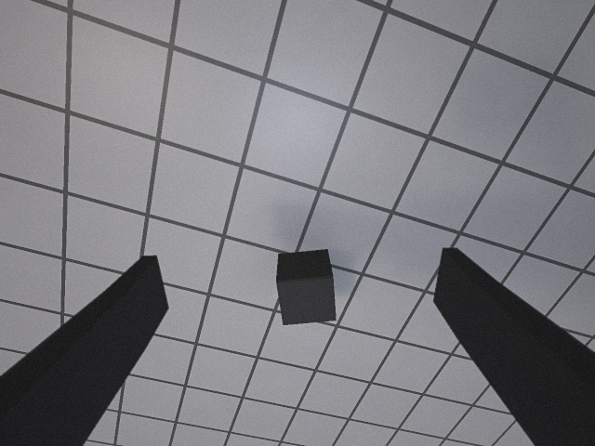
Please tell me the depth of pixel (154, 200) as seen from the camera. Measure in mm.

About 182 millimeters from the camera.

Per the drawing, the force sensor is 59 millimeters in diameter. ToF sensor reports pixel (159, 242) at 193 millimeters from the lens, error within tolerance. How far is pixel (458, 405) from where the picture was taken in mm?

The camera is 259 millimeters from pixel (458, 405).

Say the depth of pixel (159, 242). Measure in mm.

Using the given value, 193 millimeters.

